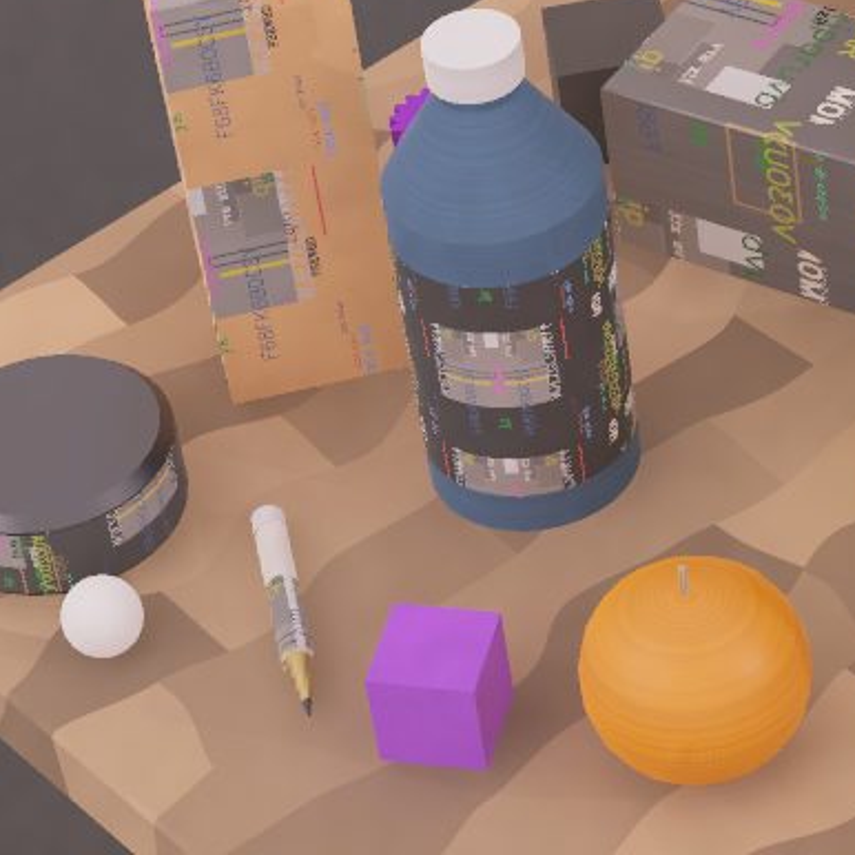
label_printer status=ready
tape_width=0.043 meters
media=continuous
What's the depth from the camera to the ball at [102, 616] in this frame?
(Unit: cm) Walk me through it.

Real size ~ 2.5 cm
Edges: (63, 616), (142, 616)
Size in pixels = 142 - 63 = 79 px
Focal length ~ 4310 px
Depth = focal length * real size / size in pixels = 4310 * 2.5 / 79 = 136.4 cm
